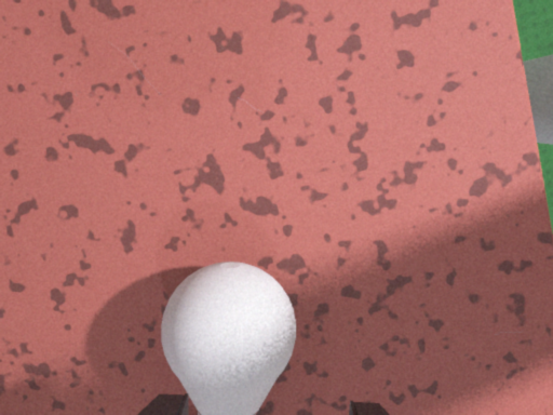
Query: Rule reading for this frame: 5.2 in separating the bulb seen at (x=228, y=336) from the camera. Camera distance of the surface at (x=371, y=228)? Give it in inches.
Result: ~6.5 in
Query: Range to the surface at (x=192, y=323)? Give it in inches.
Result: ~5.3 in
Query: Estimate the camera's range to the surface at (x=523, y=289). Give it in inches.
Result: ~6.6 in
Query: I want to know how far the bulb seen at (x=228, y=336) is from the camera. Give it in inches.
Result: 5.2 in
